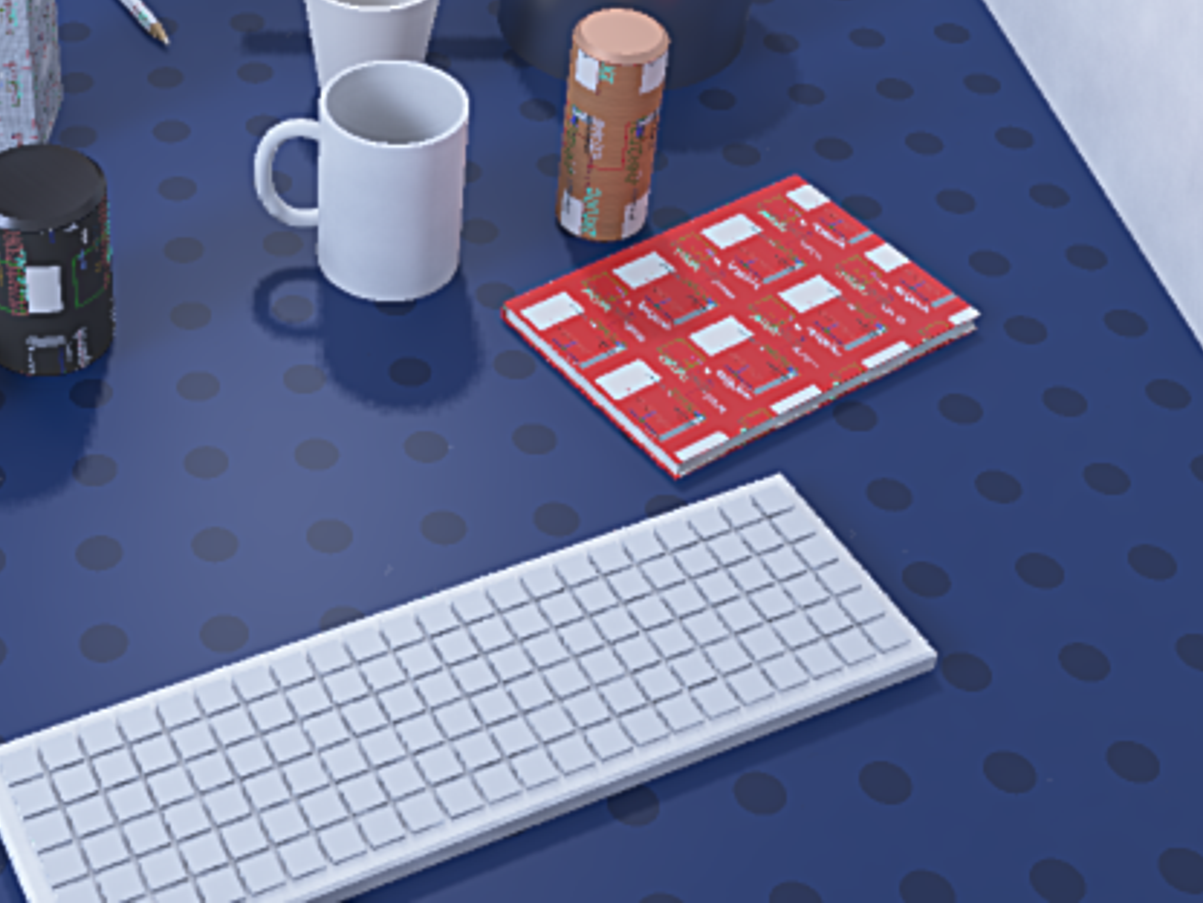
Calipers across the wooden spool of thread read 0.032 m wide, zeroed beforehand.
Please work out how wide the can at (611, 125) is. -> approximately 0.05 m
